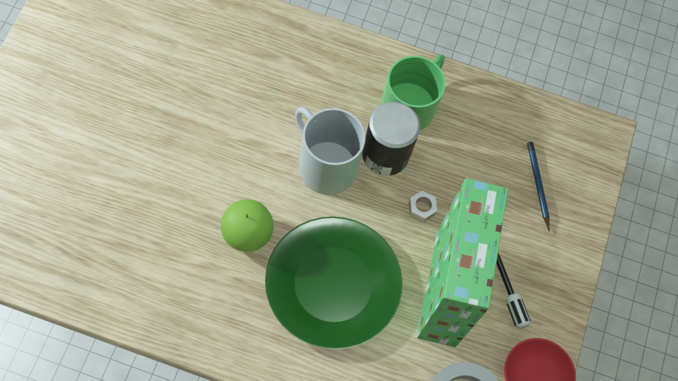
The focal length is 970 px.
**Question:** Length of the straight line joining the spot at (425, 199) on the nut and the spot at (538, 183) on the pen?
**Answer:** Around 18 cm.

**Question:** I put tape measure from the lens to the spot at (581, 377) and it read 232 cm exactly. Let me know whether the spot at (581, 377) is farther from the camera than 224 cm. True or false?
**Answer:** True.

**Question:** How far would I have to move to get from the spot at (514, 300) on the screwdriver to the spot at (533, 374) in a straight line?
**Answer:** Around 12 cm.

